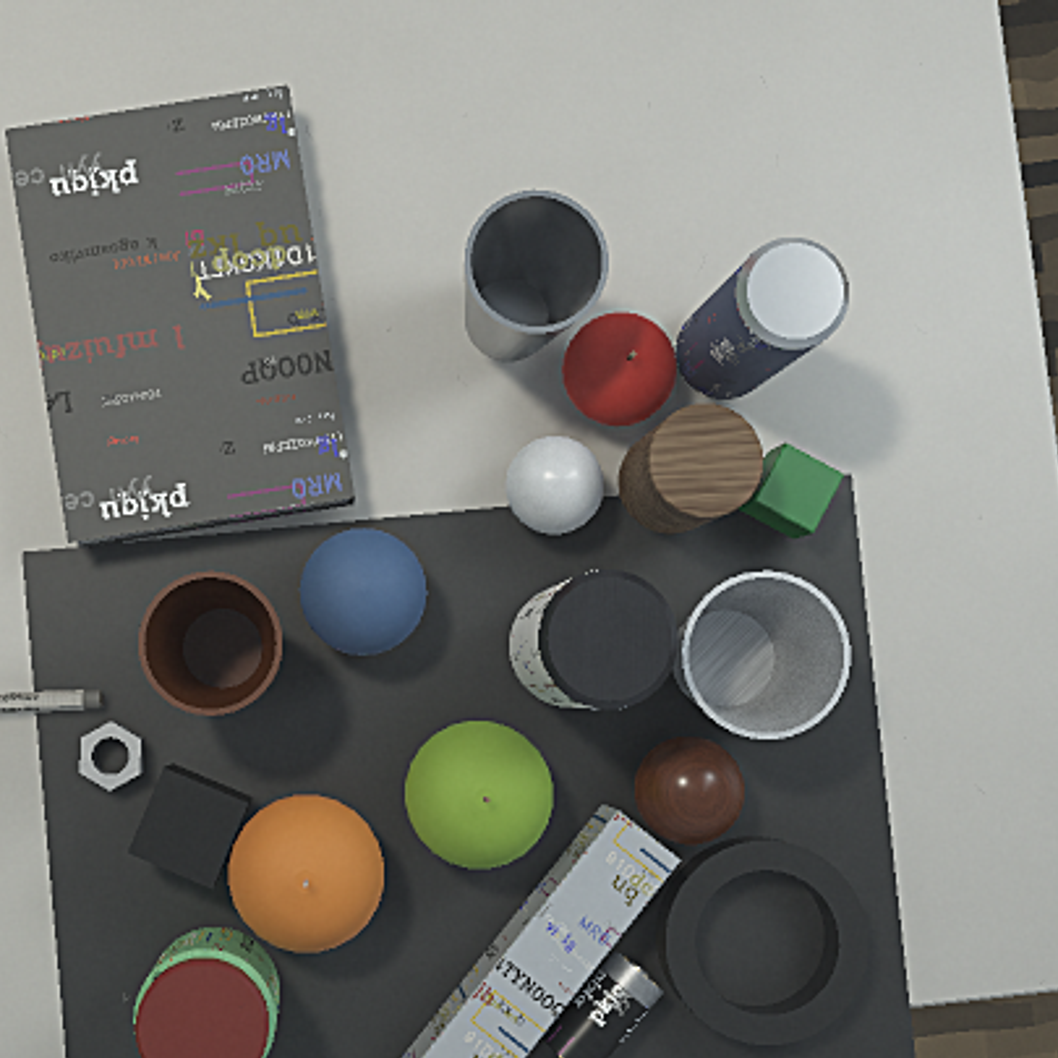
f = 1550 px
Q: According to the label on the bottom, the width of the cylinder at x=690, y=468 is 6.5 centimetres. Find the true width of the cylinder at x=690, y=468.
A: Using the given value, 6.5 centimetres.
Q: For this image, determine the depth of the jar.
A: The depth is 90.9 centimetres.
